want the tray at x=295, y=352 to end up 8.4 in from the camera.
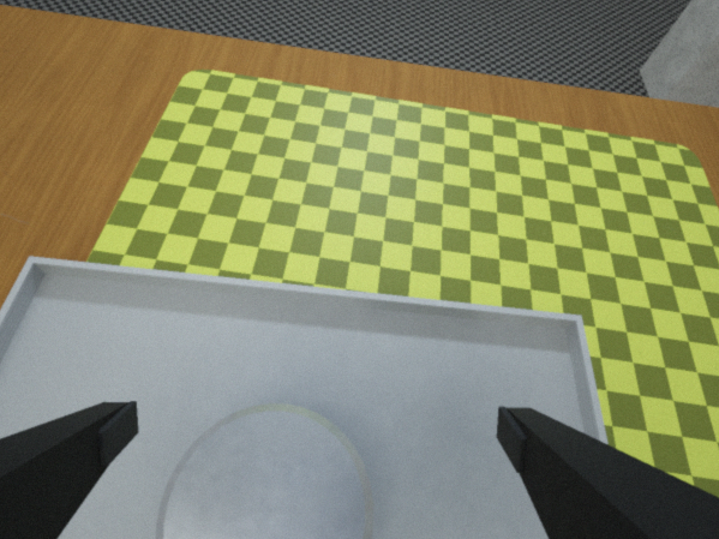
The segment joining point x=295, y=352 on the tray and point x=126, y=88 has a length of 10 in.
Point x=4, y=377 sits 8.6 in from the camera.
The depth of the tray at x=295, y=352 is 9.4 in.
